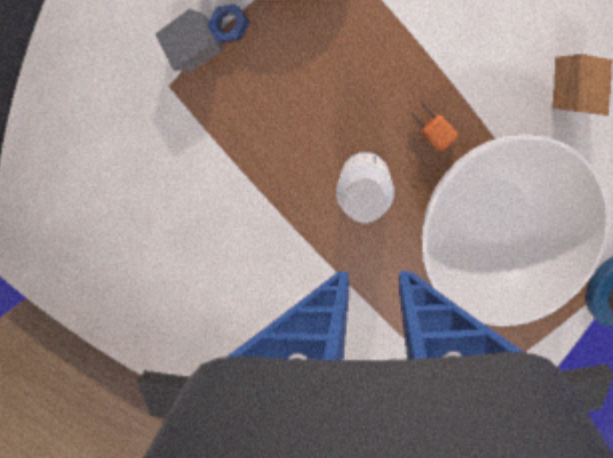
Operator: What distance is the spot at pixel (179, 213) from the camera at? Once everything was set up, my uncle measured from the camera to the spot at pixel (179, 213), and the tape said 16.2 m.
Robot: About 16.2 inches, going by the photo. Is 16.2 m a typo?
